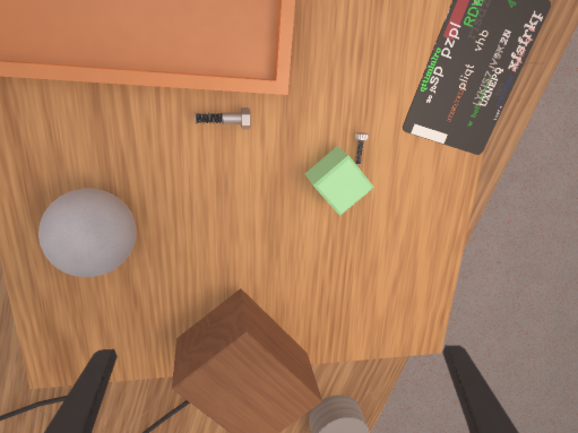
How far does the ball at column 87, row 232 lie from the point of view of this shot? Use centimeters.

19 cm

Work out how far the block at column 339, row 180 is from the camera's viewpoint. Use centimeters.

22 cm

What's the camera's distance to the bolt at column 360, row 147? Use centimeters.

23.5 cm

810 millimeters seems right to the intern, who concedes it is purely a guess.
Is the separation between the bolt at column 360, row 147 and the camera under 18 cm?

No

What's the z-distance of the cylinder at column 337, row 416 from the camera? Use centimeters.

29.2 cm

